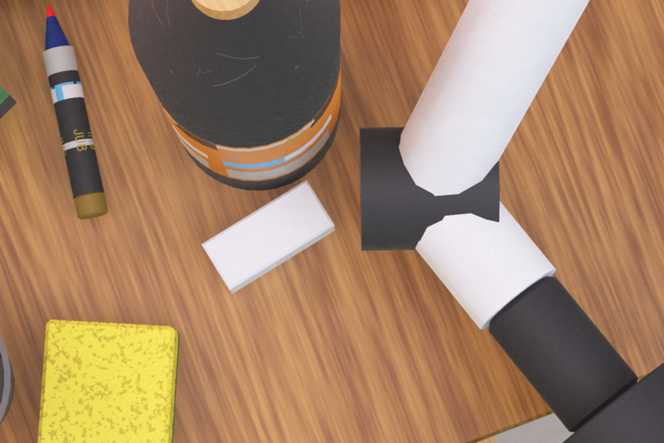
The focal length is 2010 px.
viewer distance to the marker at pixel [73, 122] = 104.5 cm
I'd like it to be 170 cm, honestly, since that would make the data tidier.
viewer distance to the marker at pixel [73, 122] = 104.5 cm
